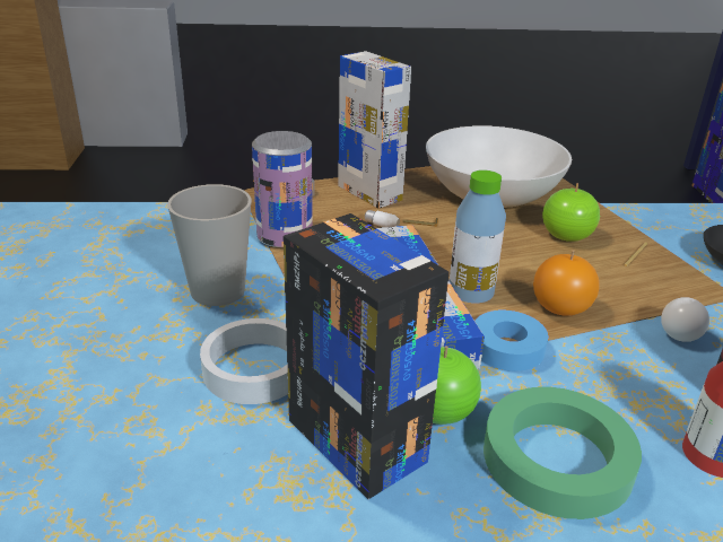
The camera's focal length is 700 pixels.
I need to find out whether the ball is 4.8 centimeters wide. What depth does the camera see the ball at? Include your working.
True span ≈ 4.2 cm
Opposite edges: (669, 303), (702, 335)
Span in pixels = √((702 − 669)² + (335 − 303)²) = 46 px
Distance = focal length × true span ÷ span in pixels = 700 × 4.2 ÷ 46 = 63.9 cm
